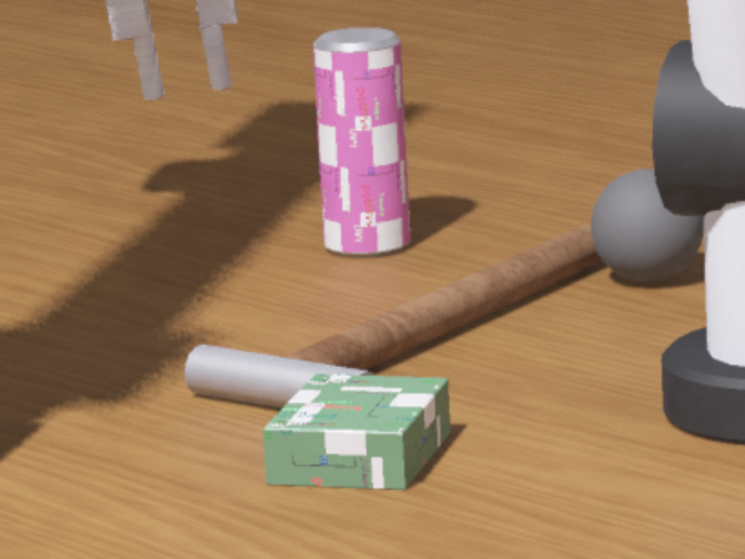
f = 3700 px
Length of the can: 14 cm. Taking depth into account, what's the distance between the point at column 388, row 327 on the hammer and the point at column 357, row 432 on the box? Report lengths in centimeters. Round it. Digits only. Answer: 21
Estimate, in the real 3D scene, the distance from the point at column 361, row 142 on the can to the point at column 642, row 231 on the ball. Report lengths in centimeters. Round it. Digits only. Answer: 20
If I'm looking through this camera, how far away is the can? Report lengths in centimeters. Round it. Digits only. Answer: 225
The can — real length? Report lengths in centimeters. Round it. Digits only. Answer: 14
